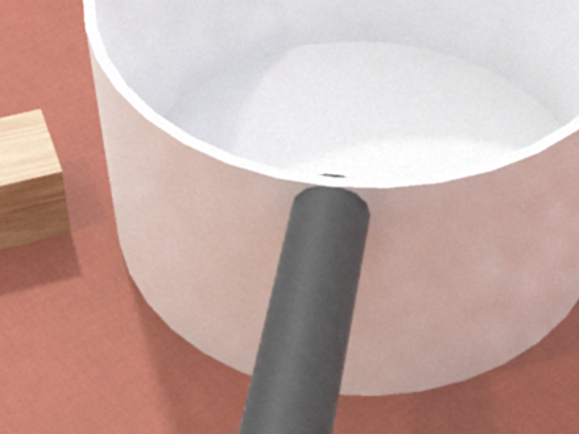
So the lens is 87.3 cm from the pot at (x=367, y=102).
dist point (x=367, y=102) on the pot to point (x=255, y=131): 5.8 cm.
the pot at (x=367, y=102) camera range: 87.3 cm.
